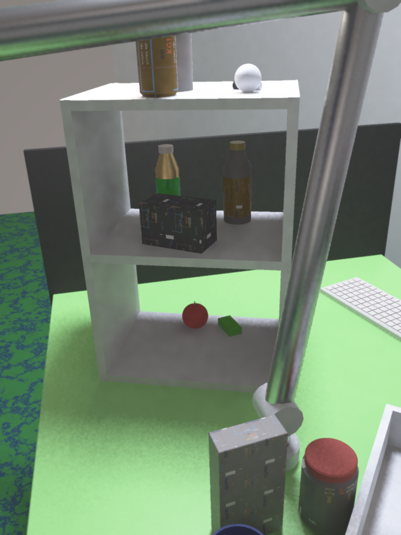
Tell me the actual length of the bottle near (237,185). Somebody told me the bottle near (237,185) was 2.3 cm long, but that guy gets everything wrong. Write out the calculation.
Distance from the camera: about 100.1 cm
Edge pixels: (237, 140), (237, 224)
Span in pixels = 224 - 140 = 84 px
Focal length: about 500 px
Real span = distance from the camera * span in pixels / focal length = 100.1 * 84 / 500 = 16.8 cm
